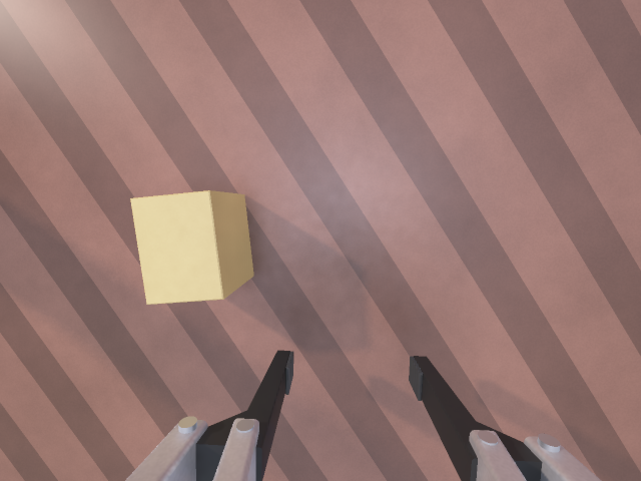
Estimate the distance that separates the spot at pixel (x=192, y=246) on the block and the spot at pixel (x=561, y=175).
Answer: I'd say 162mm.
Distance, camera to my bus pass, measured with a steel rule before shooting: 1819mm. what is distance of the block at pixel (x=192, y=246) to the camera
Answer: That's 113mm.
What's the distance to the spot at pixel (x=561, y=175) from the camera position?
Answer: Roughly 138mm.
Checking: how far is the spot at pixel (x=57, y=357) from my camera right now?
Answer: Its depth is about 168mm.
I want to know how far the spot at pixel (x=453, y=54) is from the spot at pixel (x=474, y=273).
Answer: About 100mm, straight-line.
